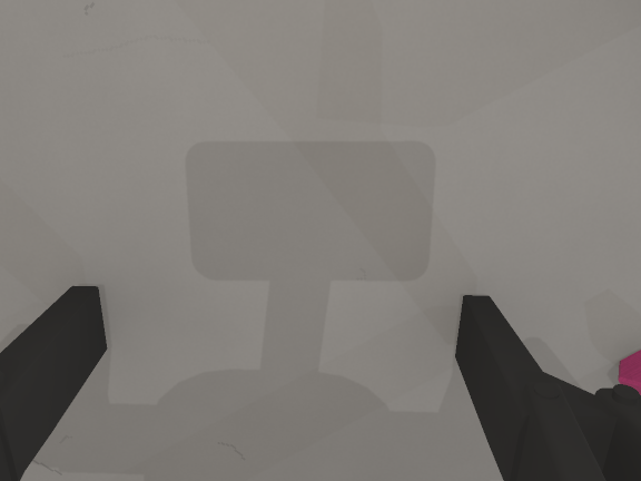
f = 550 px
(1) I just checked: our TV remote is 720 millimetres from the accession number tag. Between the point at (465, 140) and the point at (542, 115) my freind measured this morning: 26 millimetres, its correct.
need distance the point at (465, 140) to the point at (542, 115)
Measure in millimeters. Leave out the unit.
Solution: 26
